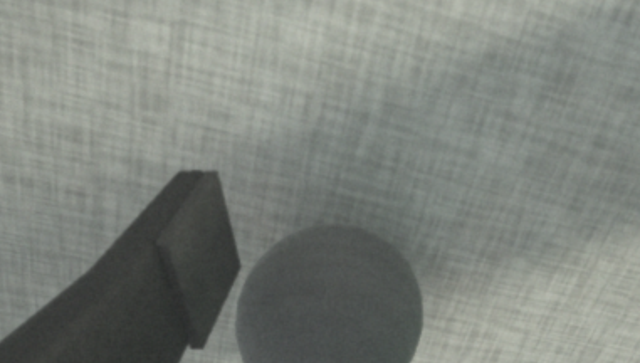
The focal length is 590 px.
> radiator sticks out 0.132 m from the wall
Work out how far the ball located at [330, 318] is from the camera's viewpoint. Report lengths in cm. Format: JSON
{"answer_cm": 12.1}
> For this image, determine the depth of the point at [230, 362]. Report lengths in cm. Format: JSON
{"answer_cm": 18.7}
